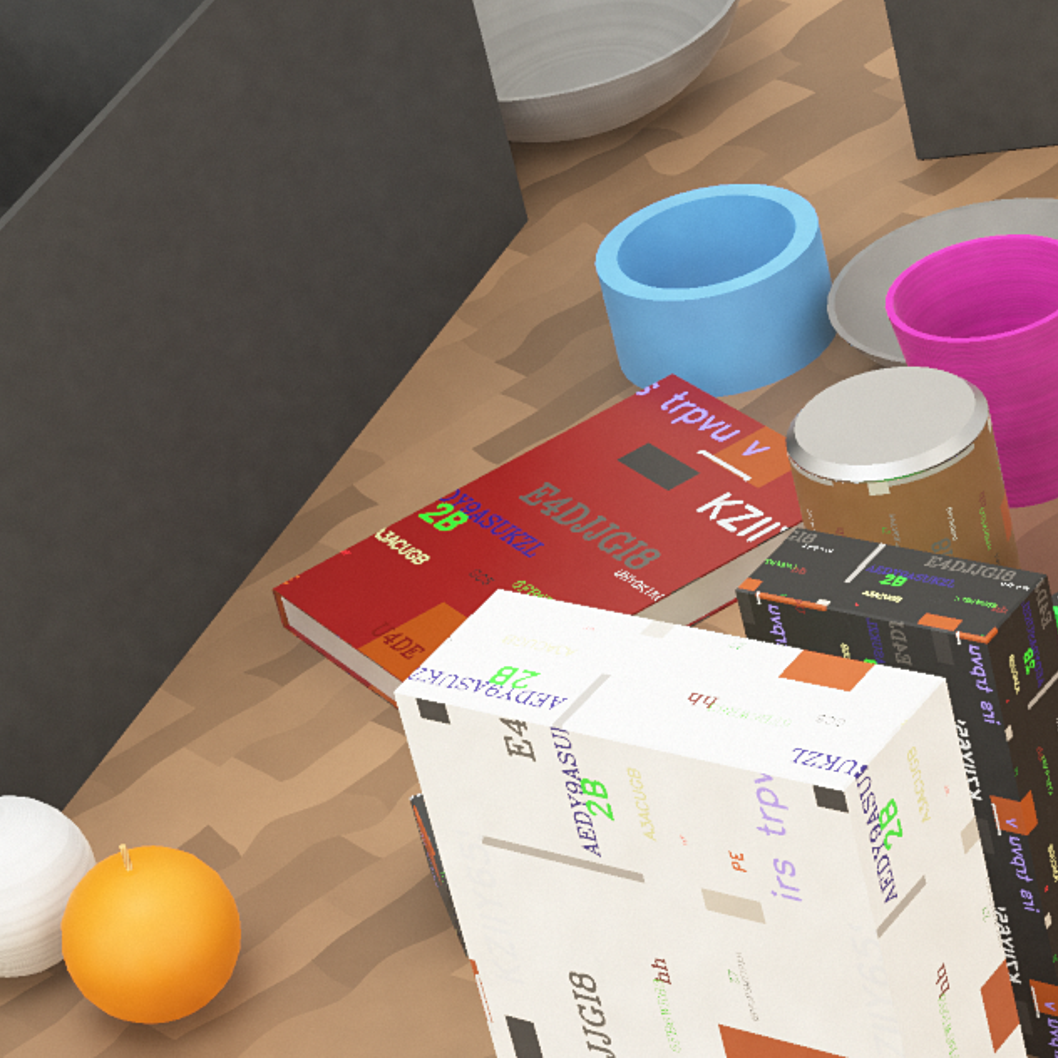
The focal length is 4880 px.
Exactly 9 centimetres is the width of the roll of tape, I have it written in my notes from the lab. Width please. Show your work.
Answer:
Real size ≈ 9.0 cm (as stated)
So the width is 9.0 cm.
